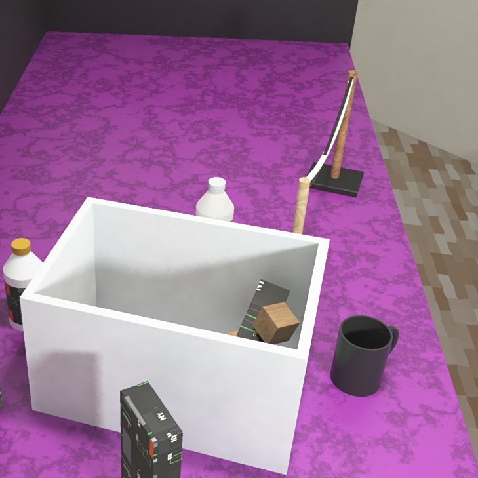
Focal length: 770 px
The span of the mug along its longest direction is 12.3 cm.
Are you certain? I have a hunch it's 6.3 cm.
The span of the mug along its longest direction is 12.3 cm.
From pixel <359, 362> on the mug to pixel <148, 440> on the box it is 40.8 cm.
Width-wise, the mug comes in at 7.5 cm.
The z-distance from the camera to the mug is 113 cm.
